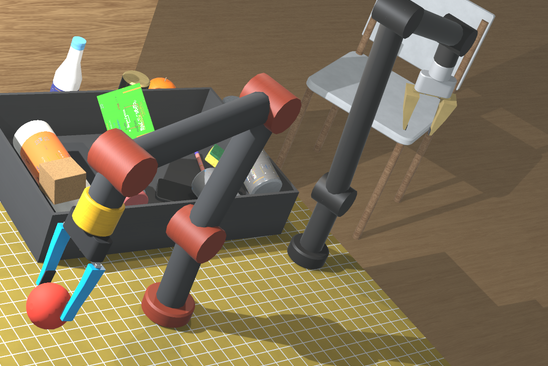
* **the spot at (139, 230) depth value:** 8.4 feet
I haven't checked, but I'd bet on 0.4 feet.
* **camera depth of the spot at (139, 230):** 8.4 feet
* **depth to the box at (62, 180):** 8.1 feet
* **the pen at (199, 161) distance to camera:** 9.6 feet
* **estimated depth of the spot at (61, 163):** 8.2 feet
